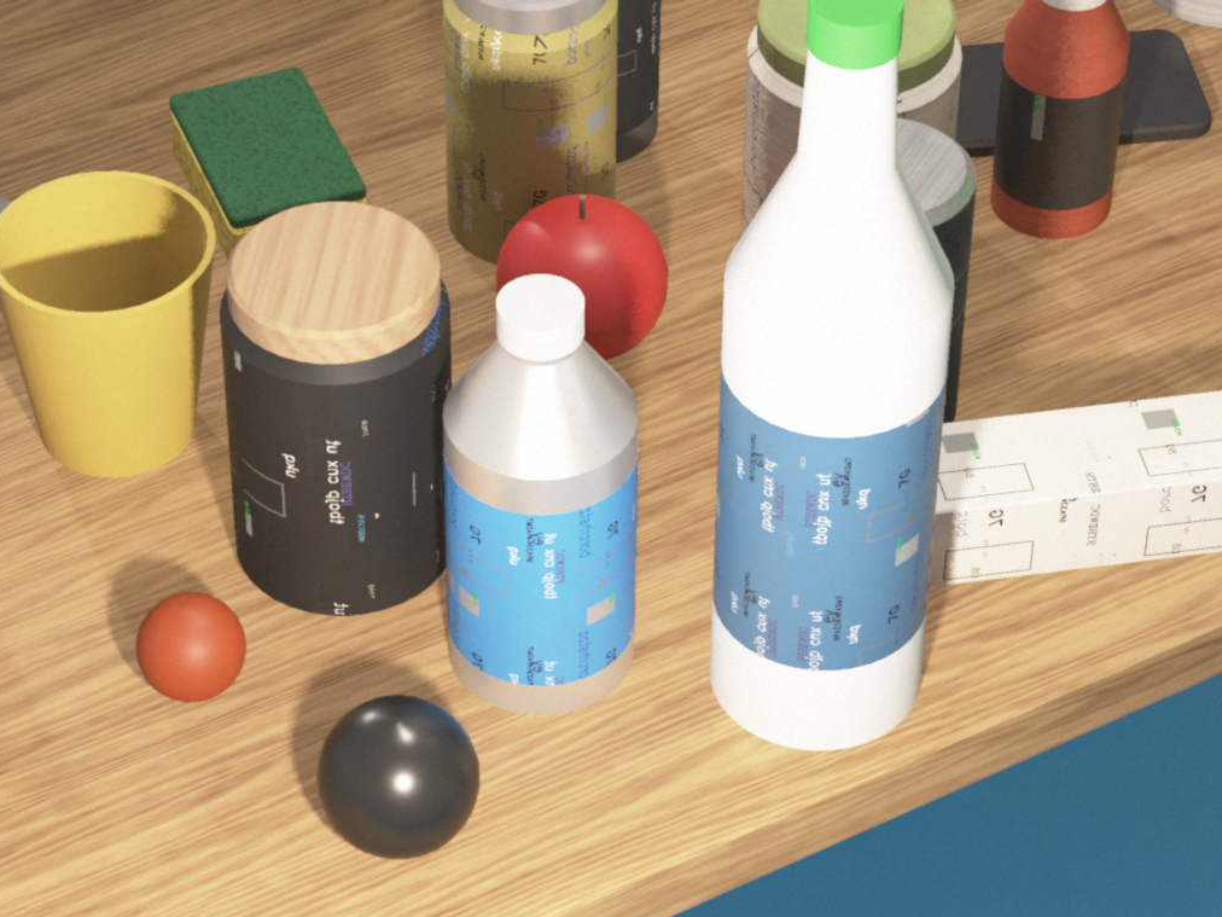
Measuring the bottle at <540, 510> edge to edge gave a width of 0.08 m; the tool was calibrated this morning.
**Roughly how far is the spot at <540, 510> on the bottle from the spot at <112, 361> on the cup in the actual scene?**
It comes to 0.24 m.

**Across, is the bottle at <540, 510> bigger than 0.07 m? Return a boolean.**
true

